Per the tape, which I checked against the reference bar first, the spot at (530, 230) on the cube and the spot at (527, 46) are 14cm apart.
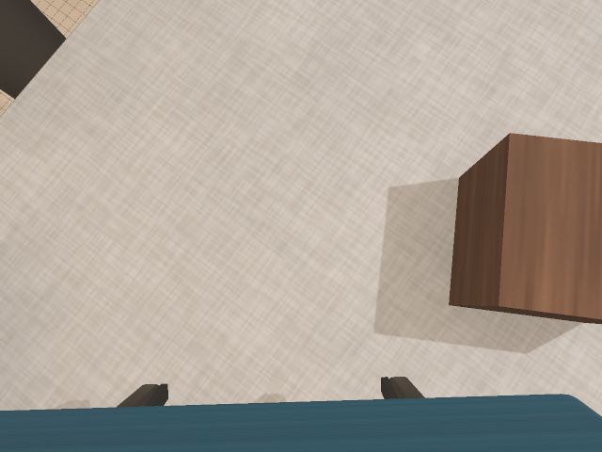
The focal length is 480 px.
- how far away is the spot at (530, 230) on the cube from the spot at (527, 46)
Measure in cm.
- It comes to 14cm.
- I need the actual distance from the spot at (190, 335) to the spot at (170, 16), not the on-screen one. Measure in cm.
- It comes to 18.5cm.
